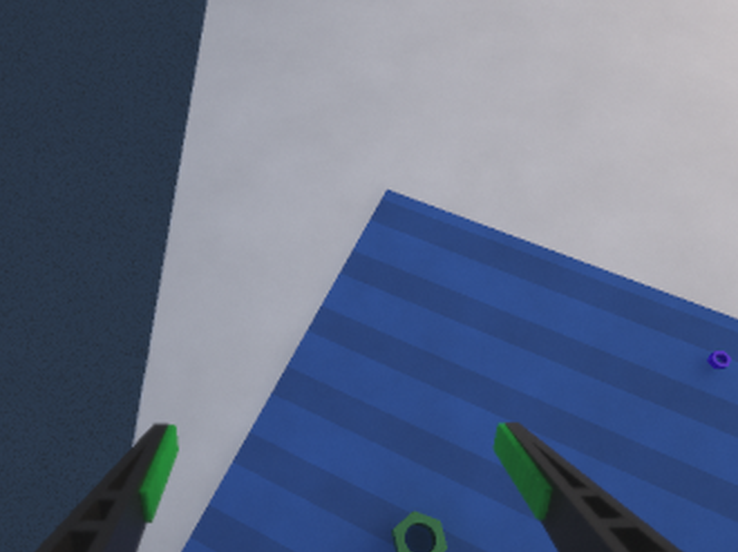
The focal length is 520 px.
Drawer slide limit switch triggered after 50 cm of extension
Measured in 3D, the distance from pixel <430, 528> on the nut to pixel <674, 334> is 20.2 cm.
